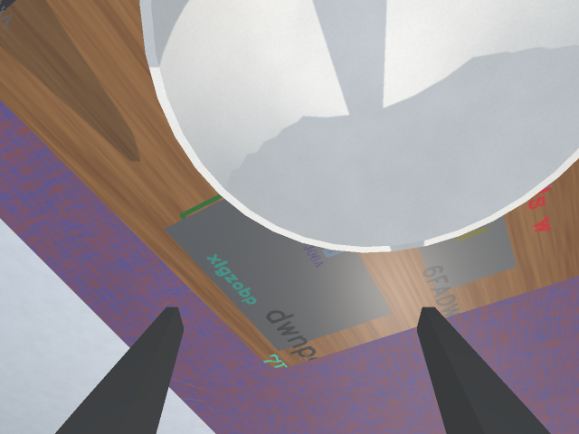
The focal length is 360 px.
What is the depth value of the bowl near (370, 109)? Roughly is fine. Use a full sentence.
The camera is separated from the bowl near (370, 109) by 15 centimeters.
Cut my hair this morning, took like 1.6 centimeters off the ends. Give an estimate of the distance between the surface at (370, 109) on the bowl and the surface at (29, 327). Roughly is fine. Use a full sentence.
The Euclidean distance from the surface at (370, 109) on the bowl to the surface at (29, 327) measures 186 centimeters.
